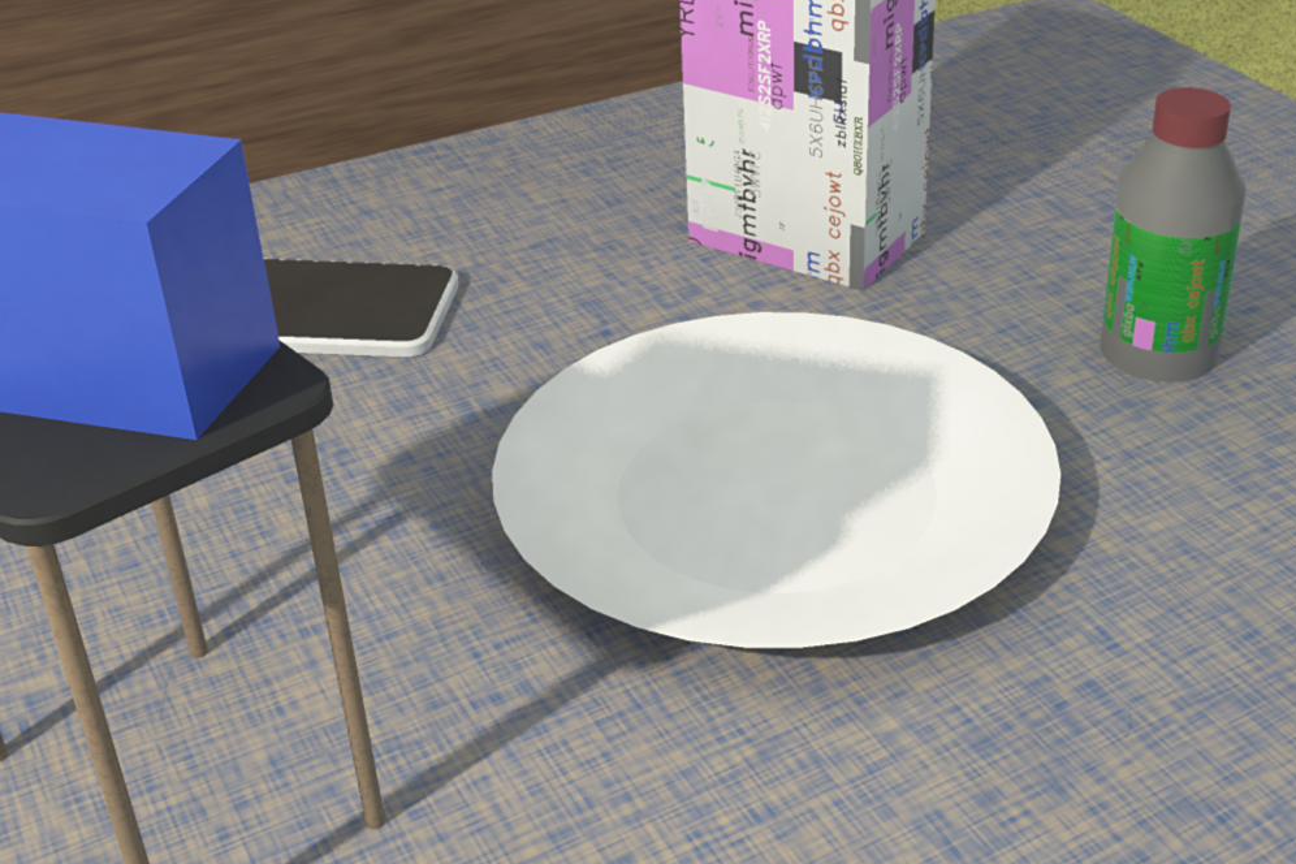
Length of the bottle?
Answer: approximately 125 millimetres
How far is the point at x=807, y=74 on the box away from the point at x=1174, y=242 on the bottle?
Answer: approximately 178 millimetres
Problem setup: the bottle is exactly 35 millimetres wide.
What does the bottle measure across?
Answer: 35 millimetres
